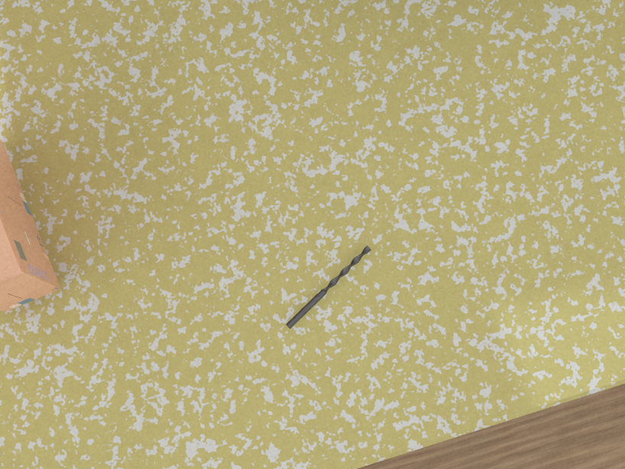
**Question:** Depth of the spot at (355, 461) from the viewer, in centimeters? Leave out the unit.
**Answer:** 58

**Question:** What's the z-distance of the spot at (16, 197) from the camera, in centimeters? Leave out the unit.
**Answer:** 56.8

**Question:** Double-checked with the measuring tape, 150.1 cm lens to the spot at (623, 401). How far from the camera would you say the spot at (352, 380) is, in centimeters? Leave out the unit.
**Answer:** 58.5

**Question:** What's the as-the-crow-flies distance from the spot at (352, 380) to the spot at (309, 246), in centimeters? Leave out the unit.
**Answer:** 6.7

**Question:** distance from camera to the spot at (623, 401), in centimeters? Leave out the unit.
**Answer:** 150.1

